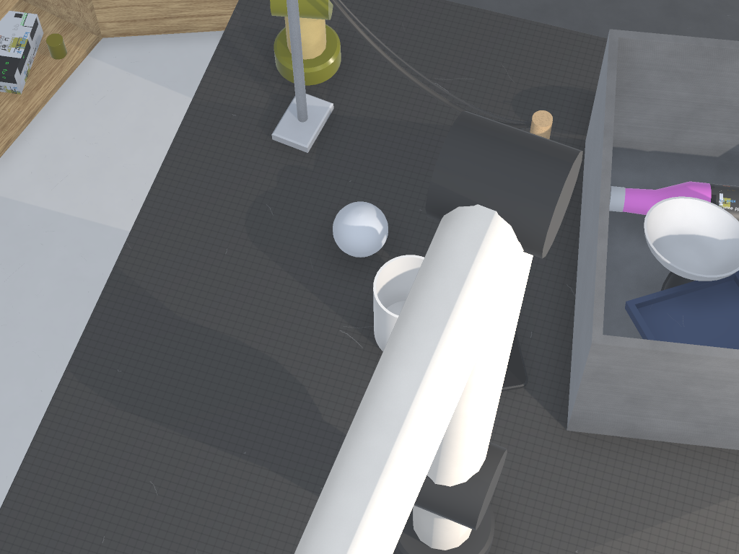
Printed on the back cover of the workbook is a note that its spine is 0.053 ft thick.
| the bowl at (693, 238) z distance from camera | 5.4 ft. |
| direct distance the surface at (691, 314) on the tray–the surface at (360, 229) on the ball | 1.3 ft. |
